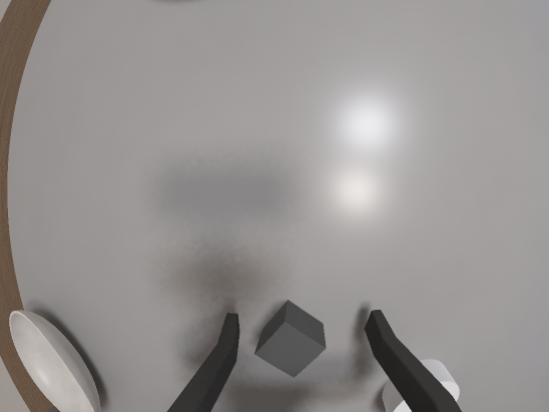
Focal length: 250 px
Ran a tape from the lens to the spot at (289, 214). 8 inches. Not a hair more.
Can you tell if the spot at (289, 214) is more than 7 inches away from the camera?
yes

